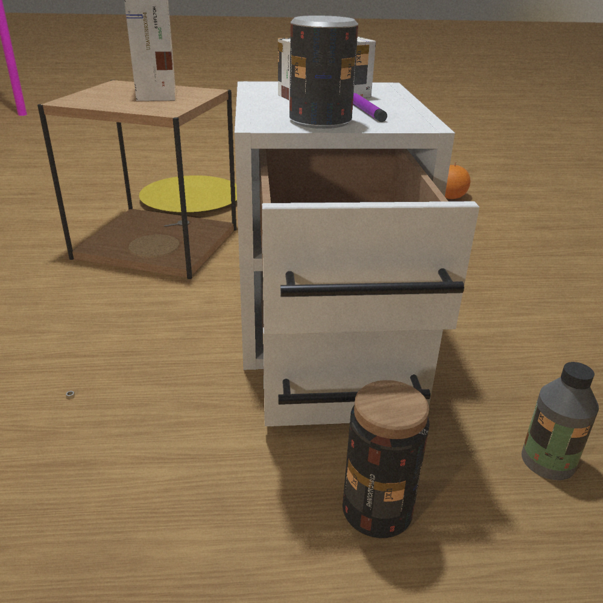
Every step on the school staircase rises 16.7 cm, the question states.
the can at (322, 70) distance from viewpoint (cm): 62.7
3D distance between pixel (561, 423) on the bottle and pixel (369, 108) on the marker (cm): 42.3
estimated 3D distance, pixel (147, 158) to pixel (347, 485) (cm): 125.6
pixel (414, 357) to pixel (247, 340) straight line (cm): 24
